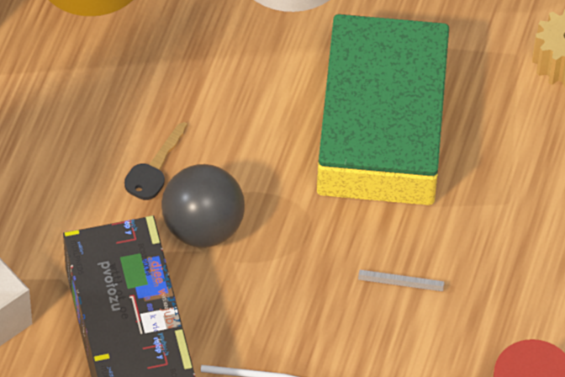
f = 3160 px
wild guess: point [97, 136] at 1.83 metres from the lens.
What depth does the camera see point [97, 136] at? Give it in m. ~1.66 metres
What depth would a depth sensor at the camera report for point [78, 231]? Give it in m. ~1.59 metres
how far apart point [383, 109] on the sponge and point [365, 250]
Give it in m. ~0.07 metres
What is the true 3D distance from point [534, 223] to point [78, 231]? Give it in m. ~0.24 metres
